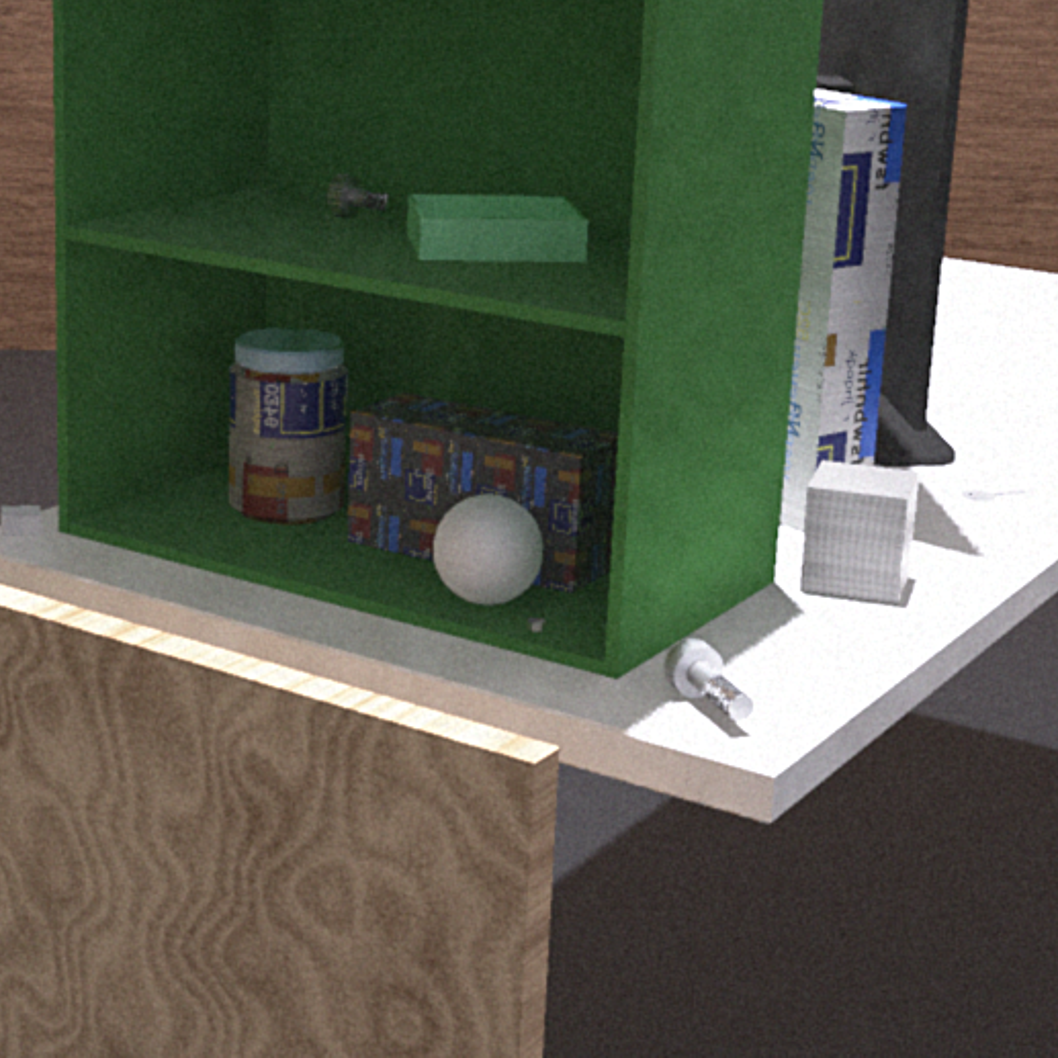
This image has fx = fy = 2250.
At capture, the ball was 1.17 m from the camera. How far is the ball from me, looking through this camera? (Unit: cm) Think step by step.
Distance: about 117.0 cm (as stated)
Answer: 117.0 cm
